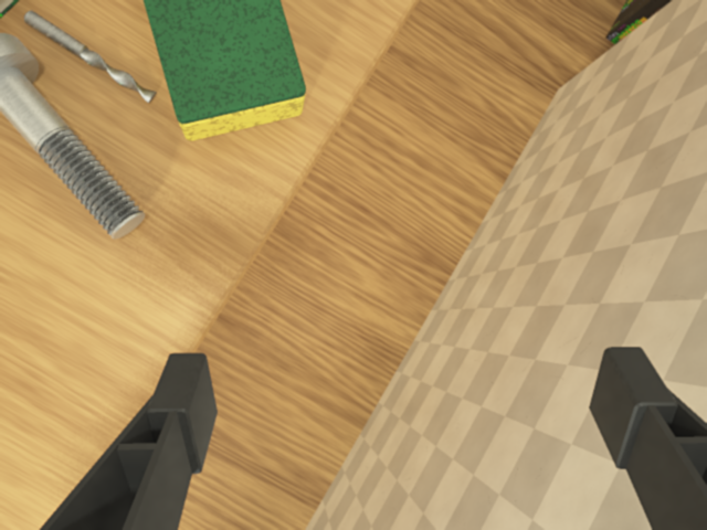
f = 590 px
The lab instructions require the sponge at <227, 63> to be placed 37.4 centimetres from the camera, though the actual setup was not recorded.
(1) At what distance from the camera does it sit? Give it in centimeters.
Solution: 28.4
